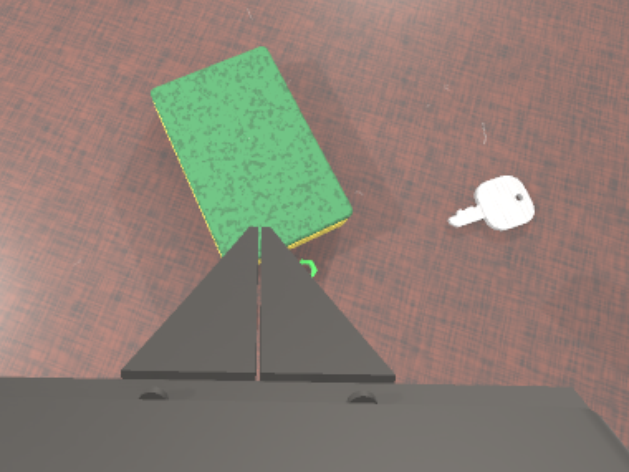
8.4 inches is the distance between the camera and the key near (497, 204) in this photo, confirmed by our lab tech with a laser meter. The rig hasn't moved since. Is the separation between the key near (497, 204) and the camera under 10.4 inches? yes
